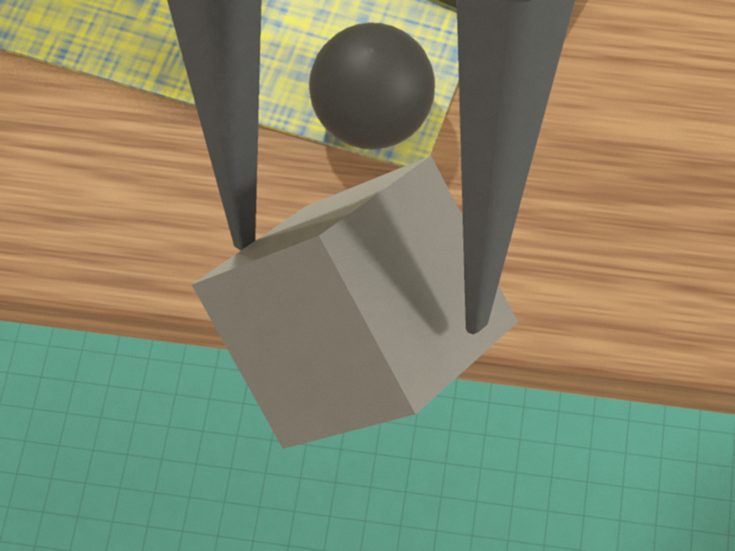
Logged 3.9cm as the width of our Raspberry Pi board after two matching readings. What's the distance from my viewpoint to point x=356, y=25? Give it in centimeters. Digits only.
76

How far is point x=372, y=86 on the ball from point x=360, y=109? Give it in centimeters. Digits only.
1.2

